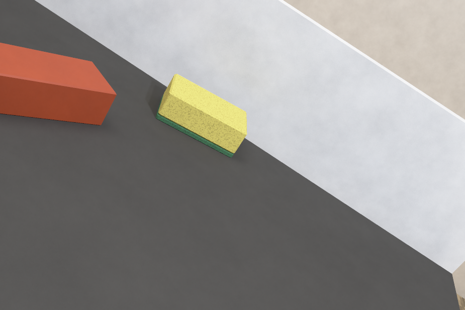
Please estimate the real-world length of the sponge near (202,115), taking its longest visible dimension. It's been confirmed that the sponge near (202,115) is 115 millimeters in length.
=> 115 millimeters
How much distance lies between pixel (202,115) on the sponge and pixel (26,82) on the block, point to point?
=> 243 millimeters
